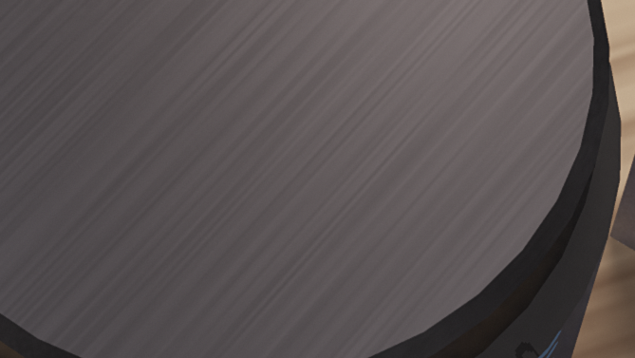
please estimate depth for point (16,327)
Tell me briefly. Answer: Looks like 0.168 m.
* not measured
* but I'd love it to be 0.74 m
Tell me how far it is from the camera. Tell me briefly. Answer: Somewhere near 0.168 m.
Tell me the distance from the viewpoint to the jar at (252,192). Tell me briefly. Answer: Depth: 0.173 m.
